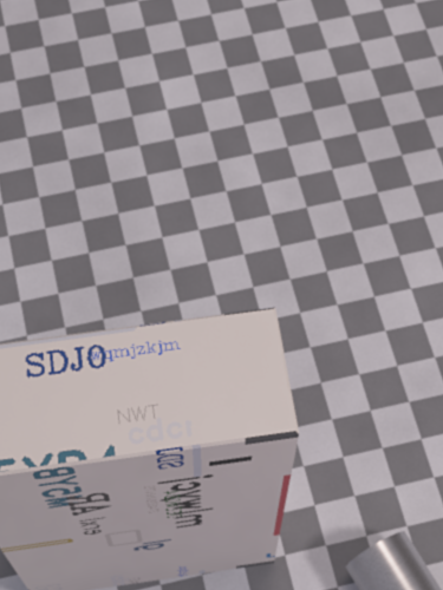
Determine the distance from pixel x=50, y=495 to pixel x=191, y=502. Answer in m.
0.05
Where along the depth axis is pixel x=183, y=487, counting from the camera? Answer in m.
0.353
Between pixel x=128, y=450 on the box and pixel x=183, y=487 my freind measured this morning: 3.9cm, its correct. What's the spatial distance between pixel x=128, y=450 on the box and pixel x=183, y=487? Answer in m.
0.039
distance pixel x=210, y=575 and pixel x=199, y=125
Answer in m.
0.21
